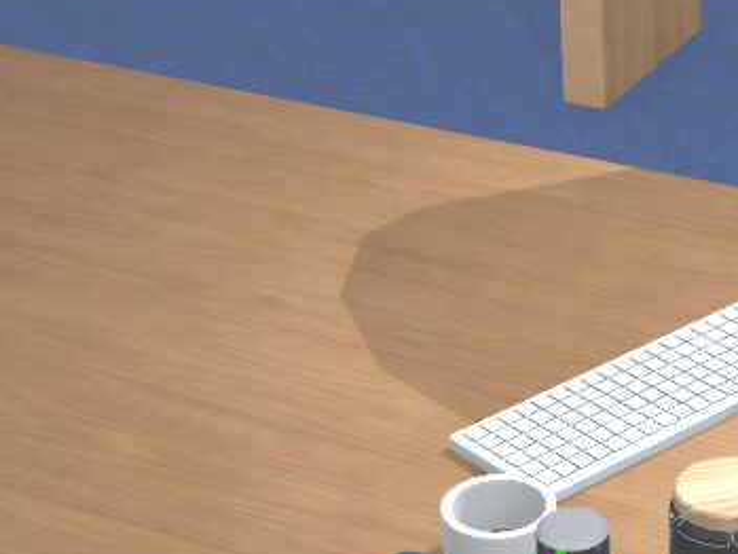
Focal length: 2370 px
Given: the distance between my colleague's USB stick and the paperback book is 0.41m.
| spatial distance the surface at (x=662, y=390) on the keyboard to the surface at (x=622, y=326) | 0.15m |
